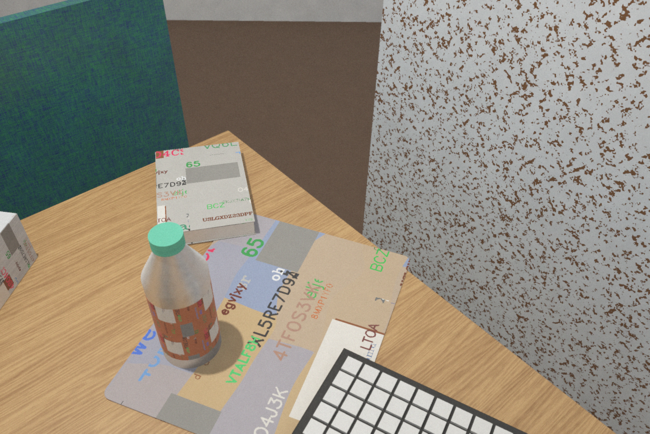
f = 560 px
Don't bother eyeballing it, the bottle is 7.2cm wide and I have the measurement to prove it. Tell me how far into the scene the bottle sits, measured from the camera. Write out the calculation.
Physical span = 7.2 cm, as given
Opposite edges: (147, 301), (212, 288)
Span in the image = √((212 − 147)² + (301 − 288)²) = 66 px
Distance from the camera = focal length × physical span ÷ span in the image = 560 × 7.2 ÷ 66 = 61.1 cm
